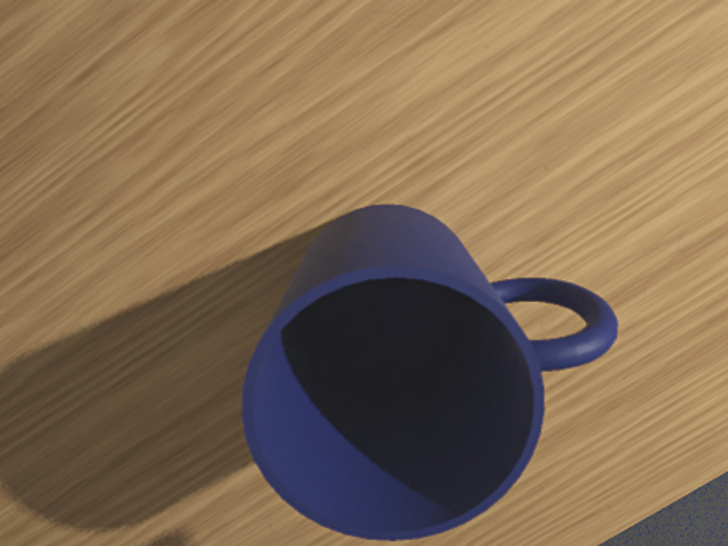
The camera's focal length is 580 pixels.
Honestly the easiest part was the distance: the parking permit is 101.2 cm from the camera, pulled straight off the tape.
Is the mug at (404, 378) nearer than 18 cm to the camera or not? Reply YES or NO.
NO
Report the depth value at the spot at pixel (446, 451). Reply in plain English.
About 19.6 cm.
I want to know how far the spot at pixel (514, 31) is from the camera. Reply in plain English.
I'd say 23.2 cm.
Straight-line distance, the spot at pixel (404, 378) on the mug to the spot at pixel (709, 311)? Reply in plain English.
Straight line: 14.7 cm.
